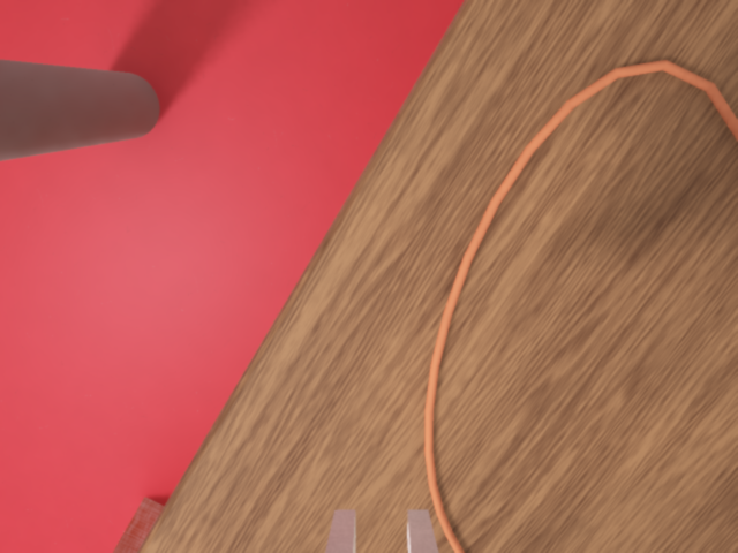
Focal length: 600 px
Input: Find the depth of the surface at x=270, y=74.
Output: I'd estimate 32.7 inches.
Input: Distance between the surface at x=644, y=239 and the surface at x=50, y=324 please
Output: Somewhere around 36.5 inches.
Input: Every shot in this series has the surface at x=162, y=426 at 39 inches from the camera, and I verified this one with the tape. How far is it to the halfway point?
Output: It works out to 19.5 inches.
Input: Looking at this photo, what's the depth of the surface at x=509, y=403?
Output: It's 10.6 inches away.
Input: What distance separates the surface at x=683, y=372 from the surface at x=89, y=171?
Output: 33 inches
